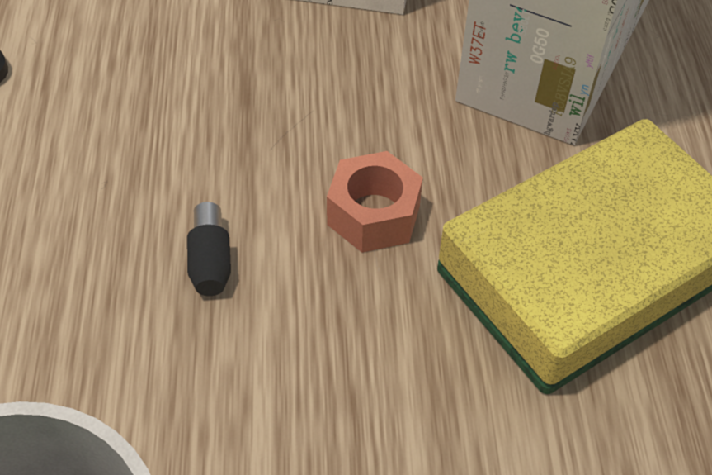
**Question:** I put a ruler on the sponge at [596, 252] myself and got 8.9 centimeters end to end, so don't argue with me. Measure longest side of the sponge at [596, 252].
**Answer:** 8.9 centimeters

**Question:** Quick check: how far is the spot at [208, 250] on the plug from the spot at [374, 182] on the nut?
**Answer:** 6.2 centimeters

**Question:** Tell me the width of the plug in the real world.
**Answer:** 1.3 centimeters

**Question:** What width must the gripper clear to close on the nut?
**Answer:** 3 centimeters

